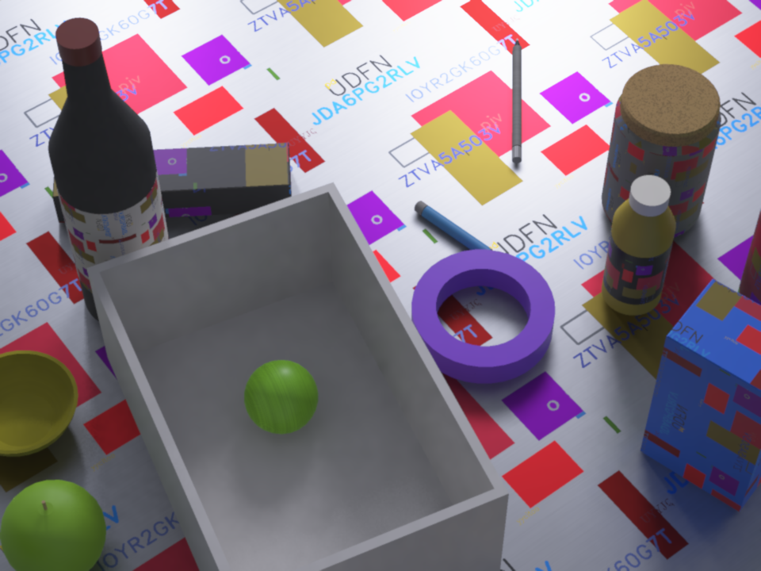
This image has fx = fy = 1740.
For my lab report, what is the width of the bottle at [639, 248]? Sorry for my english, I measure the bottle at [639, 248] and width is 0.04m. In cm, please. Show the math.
Actual size ≈ 4.0 cm (given)
No estimate is needed, so the answer is 4.0 cm.
